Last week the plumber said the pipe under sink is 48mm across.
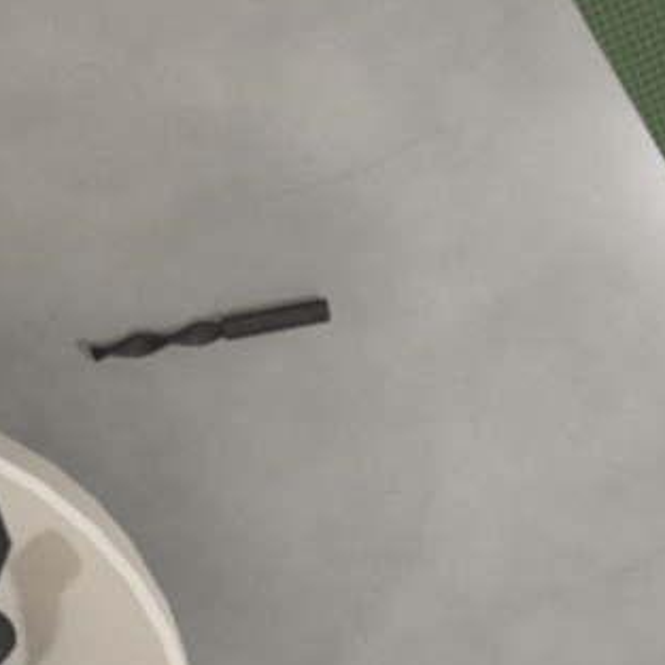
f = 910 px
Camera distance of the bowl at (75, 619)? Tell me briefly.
It's roughly 288mm from the lens.

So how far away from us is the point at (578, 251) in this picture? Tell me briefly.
About 258mm.

